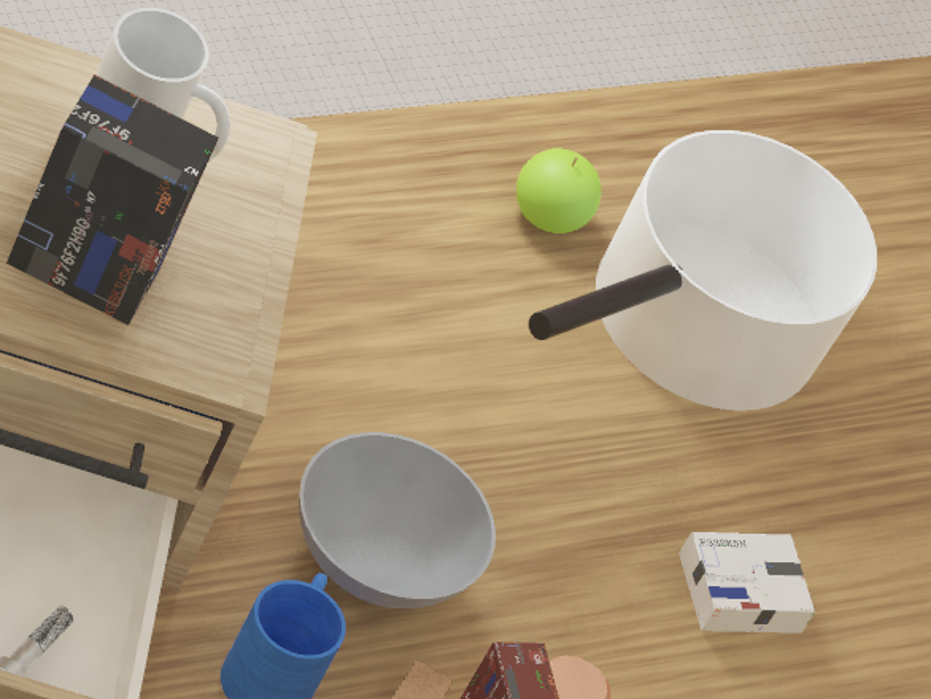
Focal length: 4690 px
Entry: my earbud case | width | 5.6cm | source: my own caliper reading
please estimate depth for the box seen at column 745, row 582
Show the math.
Physical size ≈ 9.3 cm
Endpoints: (686, 581), (805, 584)
Apparent size = √((805 - 686)² + (584 - 581)²) = 119 px
Depth = focal length · physical size / apparent size = 4690 · 9.3 / 119 = 366.5 cm
